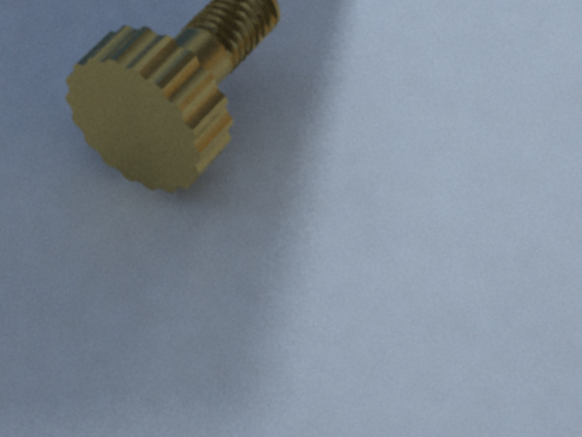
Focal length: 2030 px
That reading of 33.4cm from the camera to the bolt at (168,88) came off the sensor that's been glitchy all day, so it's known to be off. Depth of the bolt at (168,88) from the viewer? 45.1cm.
